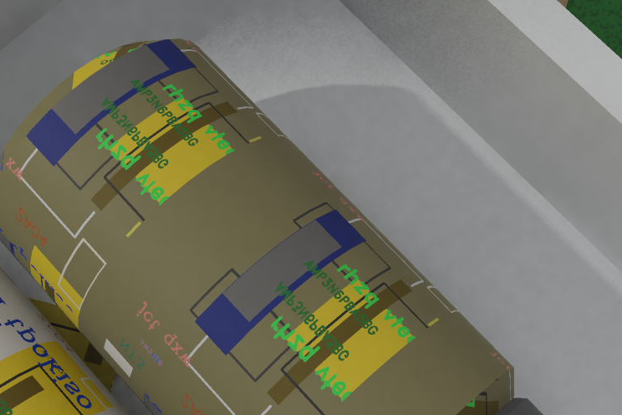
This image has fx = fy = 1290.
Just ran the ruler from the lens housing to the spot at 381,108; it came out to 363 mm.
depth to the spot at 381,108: 363 mm
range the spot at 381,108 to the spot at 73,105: 103 mm
